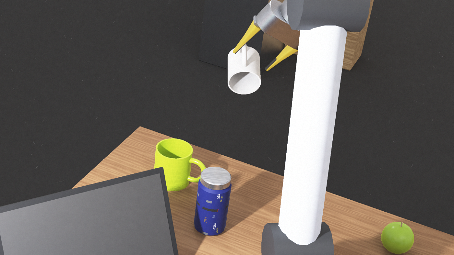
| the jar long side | 0.13 m |
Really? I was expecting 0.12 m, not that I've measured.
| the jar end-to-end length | 0.13 m |
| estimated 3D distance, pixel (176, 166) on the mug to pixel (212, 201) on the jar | 0.15 m |
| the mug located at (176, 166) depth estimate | 1.56 m |
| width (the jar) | 0.06 m |
